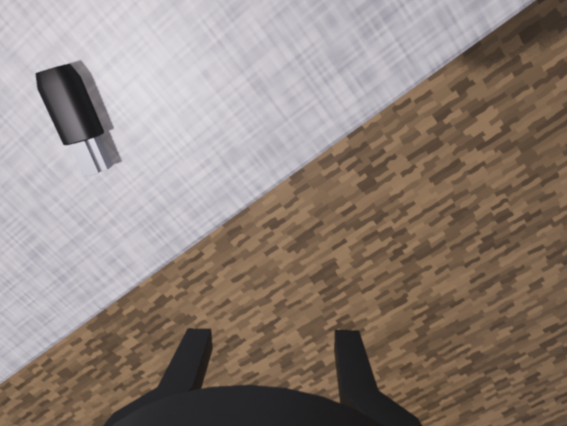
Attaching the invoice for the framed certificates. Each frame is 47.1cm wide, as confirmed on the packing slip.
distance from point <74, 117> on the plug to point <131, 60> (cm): 3.3
